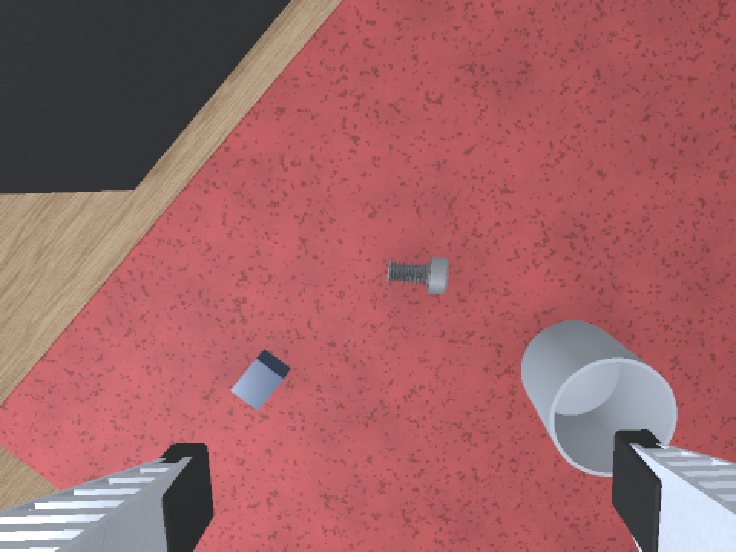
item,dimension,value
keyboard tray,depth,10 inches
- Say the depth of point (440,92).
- The distance between the lens and point (440,92) is 14.2 inches.
